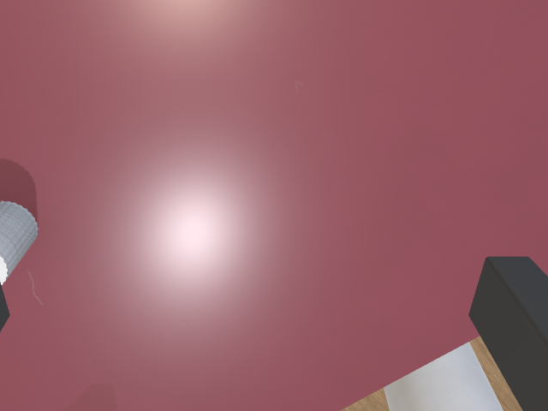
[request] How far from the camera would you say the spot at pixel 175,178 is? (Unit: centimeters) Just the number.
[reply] 17
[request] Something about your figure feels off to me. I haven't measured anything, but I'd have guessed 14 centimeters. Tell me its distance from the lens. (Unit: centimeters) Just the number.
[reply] 17
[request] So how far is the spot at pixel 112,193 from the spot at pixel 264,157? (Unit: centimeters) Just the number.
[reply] 5
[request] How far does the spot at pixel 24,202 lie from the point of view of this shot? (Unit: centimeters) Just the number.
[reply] 17
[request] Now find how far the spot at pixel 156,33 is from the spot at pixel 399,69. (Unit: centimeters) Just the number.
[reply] 7
